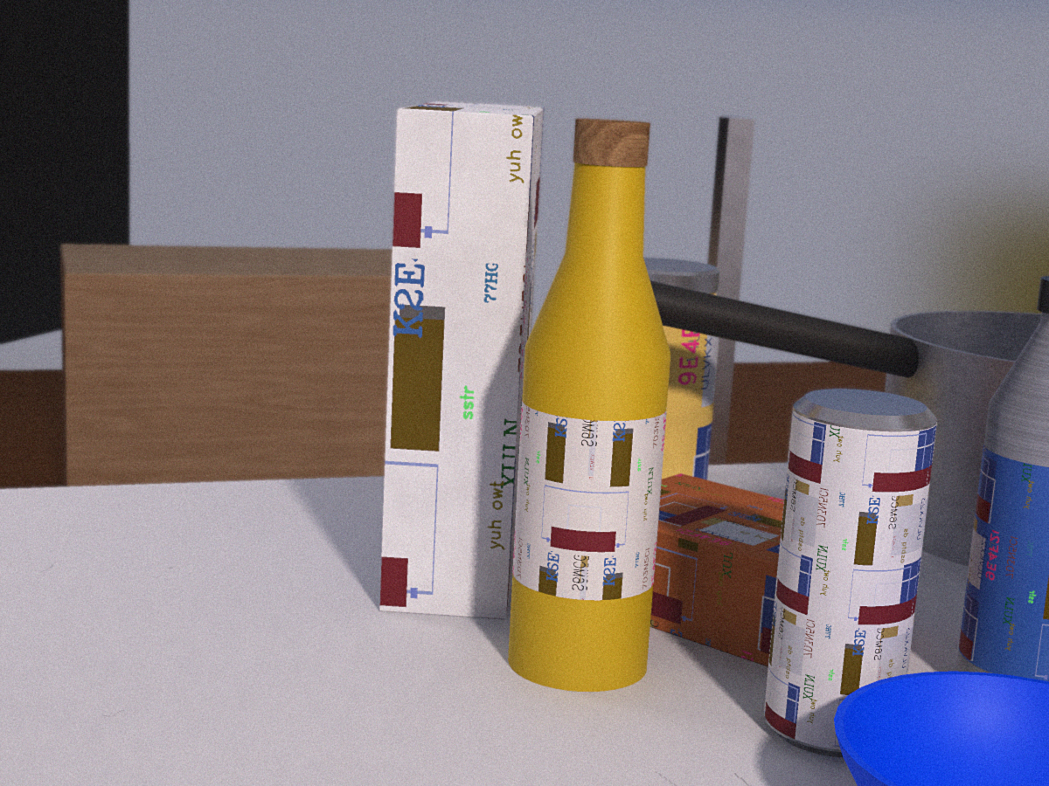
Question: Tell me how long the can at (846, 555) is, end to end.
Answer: 13.9 cm

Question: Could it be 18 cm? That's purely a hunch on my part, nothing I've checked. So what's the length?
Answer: 13.9 cm

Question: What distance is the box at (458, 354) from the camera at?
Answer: 66.2 cm

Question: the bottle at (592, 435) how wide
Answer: 5.9 cm

